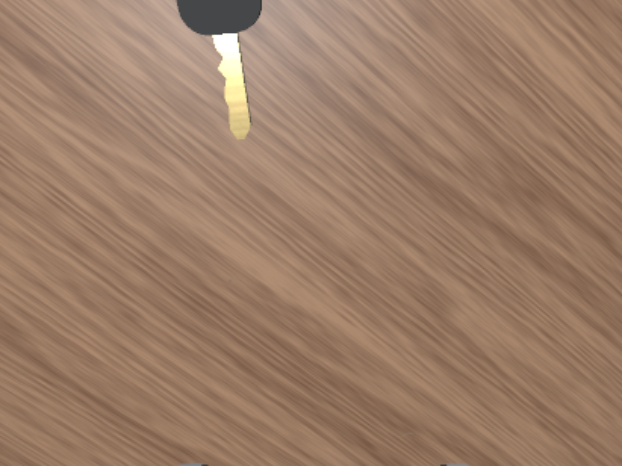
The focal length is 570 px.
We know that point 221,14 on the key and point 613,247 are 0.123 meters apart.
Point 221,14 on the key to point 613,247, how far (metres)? 0.123 meters
